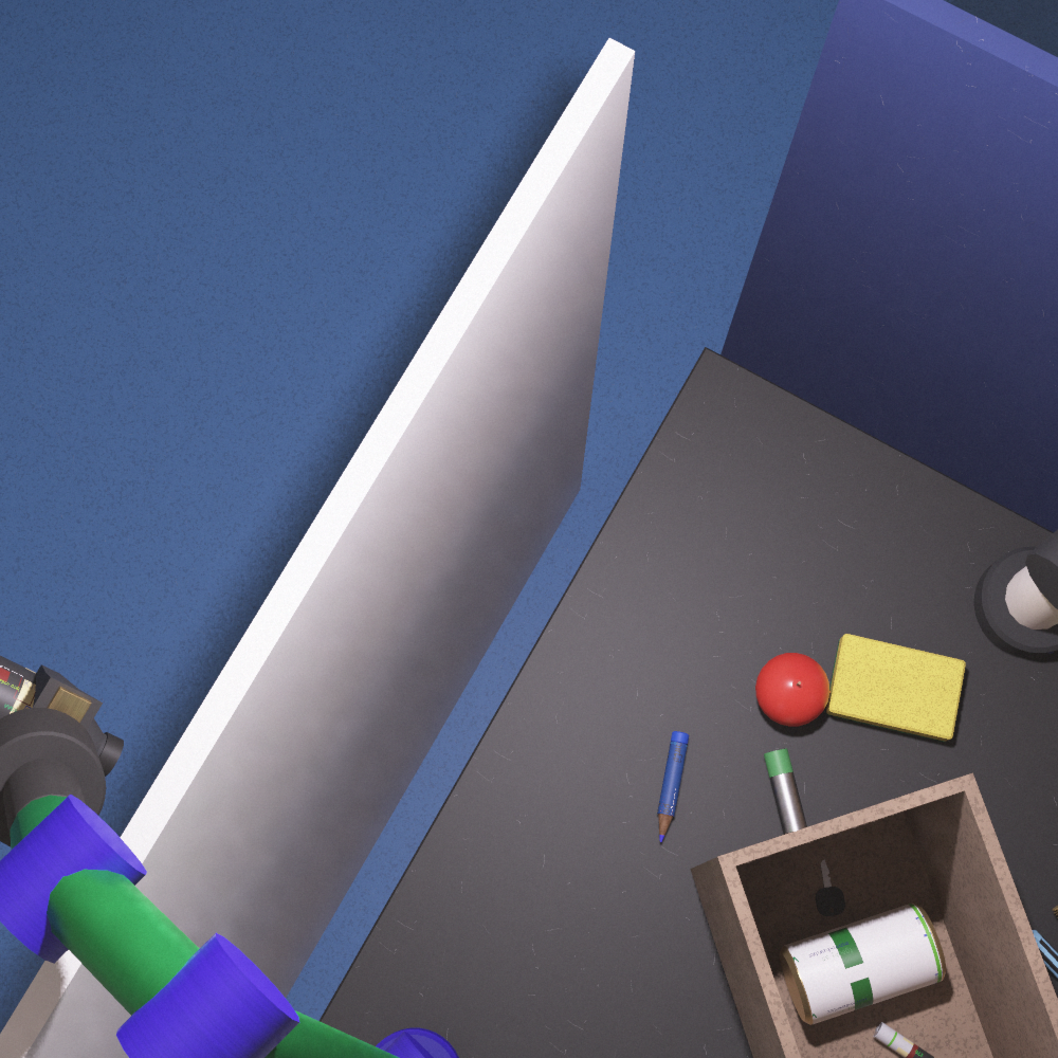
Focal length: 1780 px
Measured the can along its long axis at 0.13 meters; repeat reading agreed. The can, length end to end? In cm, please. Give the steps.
Physical span = 13.0 cm (from the question)
So the length is 13.0 cm.
